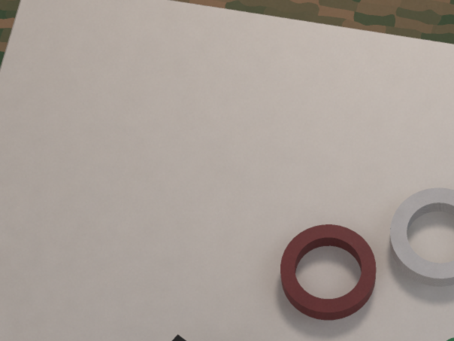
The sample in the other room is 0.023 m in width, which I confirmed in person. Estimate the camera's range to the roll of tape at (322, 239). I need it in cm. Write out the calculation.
Physical size ≈ 10.7 cm
Endpoints: (280, 272), (375, 272)
Size in the image = 375 − 280 = 95 px
Focal length ≈ 1640 px
Distance = focal length × physical size / size in the image = 1640 × 10.7 / 95 = 184.7 cm
